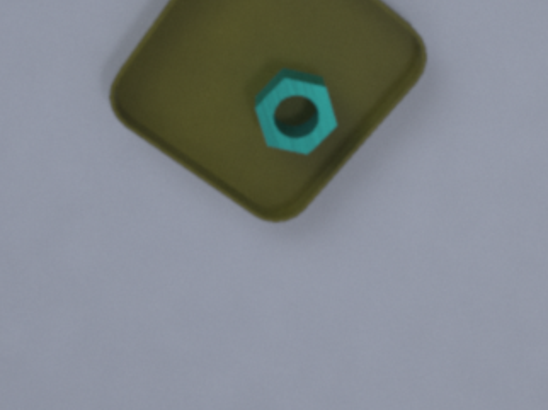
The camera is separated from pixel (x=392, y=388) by 20.7 in.
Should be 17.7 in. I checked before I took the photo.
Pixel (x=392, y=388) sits 17.7 in from the camera.
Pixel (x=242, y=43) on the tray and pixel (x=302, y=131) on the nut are 1.9 in apart.
